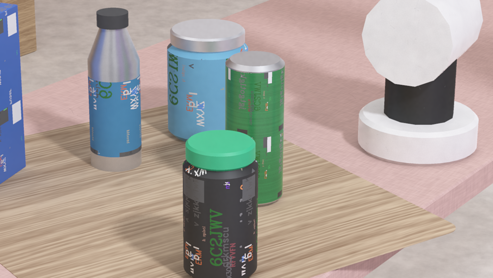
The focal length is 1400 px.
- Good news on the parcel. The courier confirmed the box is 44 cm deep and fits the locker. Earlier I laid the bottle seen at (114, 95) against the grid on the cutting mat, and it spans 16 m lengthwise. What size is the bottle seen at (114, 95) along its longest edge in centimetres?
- Roughly 16 cm. The 16 m figure must have the wrong number or unit.
